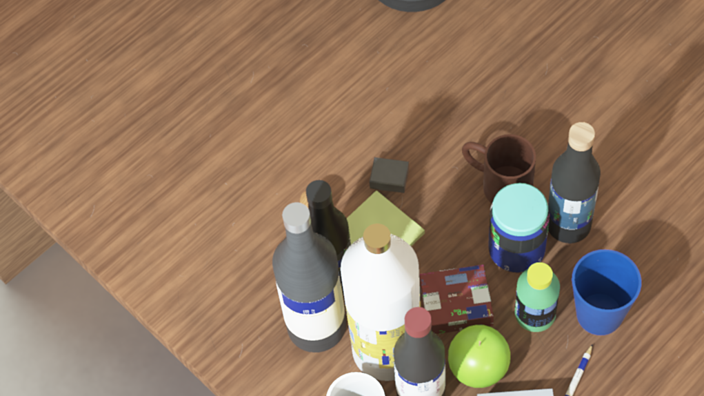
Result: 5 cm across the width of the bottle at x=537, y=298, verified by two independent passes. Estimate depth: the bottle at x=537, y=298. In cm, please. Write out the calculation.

Real size: about 5.0 cm (given)
Endpoints: (516, 295), (557, 299)
Size in pixels = sqrt((557 - 516)^2 + (299 - 295)^2) = 41 px
Focal length: about 1520 px
Depth = focal length * real size / size in pixels = 1520 * 5.0 / 41 = 185.4 cm
